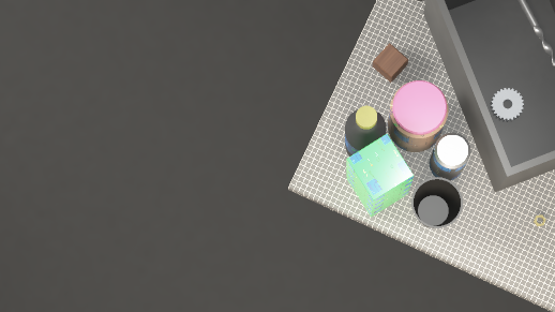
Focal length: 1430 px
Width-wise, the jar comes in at 0.08 m.
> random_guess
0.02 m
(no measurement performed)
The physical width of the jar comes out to 0.08 m.
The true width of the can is 0.05 m.
